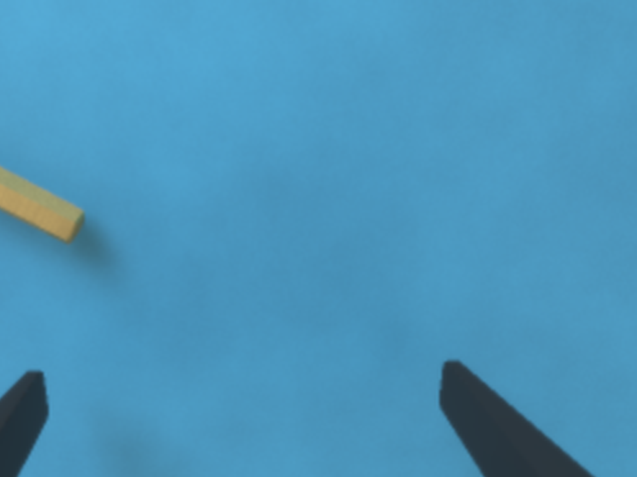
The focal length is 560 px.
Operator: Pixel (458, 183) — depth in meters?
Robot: 0.138 m.
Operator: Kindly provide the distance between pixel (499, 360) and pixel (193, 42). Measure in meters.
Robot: 0.107 m.
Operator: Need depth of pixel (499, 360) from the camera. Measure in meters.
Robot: 0.15 m.
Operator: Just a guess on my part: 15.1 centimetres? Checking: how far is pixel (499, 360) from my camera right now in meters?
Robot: 0.15 m.
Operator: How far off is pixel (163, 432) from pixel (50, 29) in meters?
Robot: 0.101 m.
